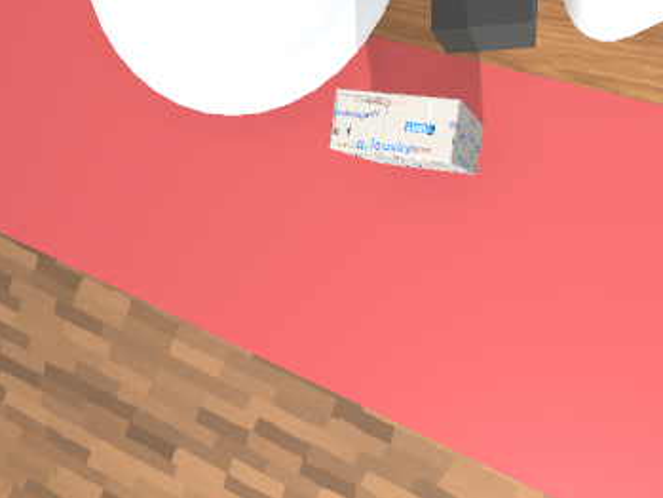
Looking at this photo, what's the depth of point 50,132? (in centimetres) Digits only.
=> 50.6
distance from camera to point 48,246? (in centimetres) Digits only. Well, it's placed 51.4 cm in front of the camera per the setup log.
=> 51.4
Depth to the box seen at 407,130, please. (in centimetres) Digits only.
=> 31.6
